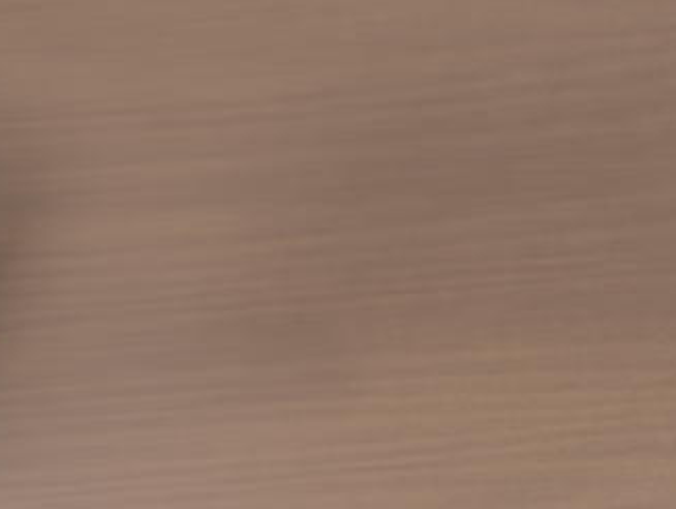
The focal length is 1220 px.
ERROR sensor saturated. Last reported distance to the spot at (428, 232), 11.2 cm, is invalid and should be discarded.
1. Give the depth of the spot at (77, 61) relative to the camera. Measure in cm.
20.9
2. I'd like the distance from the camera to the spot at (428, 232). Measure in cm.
20.6
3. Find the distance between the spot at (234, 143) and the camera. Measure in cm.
20.8
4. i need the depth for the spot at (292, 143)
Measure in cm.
20.8
